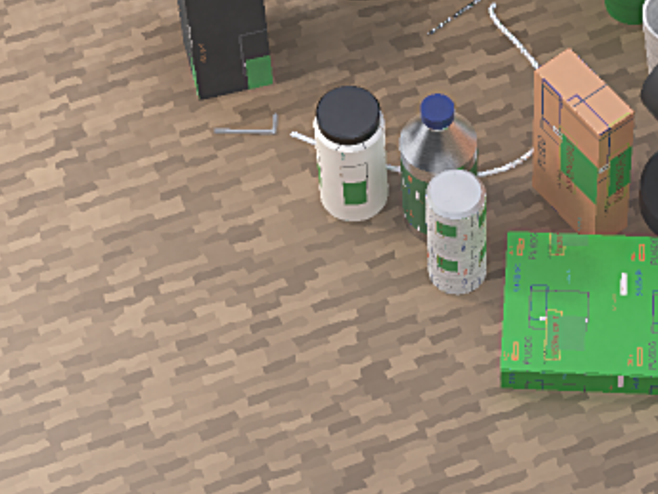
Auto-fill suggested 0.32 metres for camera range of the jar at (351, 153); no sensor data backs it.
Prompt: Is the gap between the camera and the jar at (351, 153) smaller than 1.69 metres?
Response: No.

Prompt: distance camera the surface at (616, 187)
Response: 2.65 metres.

